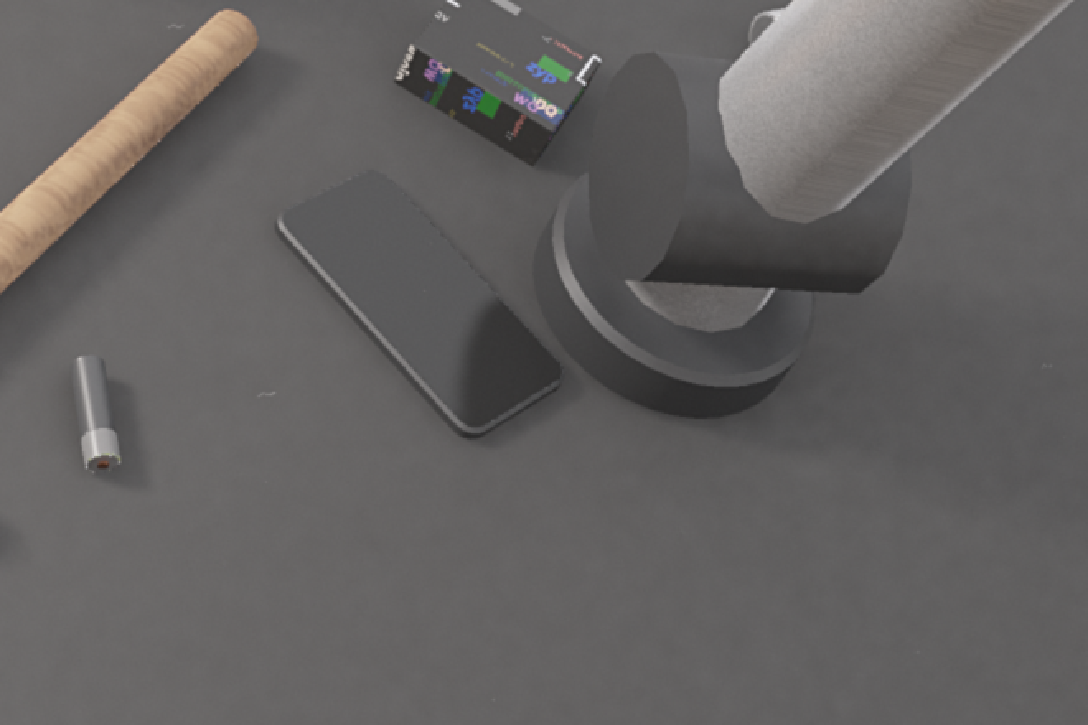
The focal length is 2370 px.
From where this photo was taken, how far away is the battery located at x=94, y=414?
About 38.9 inches.
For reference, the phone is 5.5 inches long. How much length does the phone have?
It's 5.5 inches long.
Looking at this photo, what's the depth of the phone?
It's 42 inches away.
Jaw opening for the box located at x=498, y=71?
3.1 inches wide.
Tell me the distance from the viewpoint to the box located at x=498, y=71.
45.4 inches from the camera.
